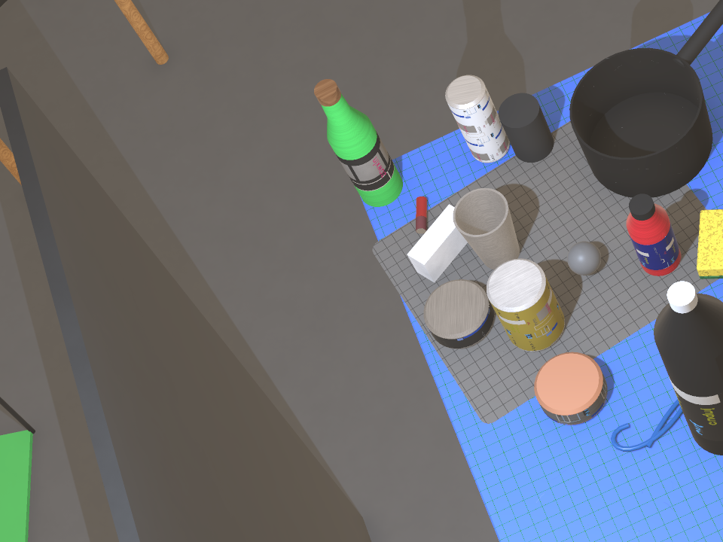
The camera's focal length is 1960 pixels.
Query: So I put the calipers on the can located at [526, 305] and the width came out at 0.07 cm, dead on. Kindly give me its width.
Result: About 0.07 m, going by the photo. Is 0.07 cm a typo?
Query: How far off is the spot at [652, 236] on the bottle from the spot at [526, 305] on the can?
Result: 0.18 m
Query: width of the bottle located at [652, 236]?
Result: 0.05 m
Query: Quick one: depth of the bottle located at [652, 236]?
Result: 2.35 m
